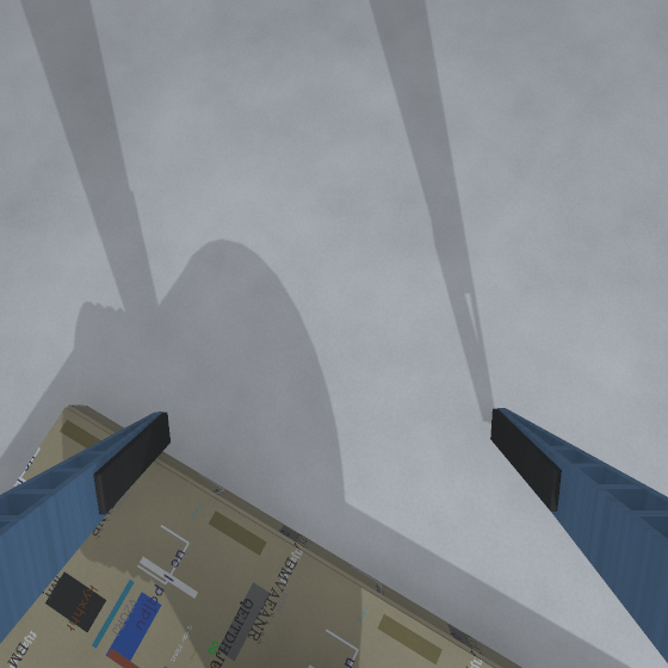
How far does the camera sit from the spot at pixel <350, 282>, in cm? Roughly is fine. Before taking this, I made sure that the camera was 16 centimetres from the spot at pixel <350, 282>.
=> 16 centimetres
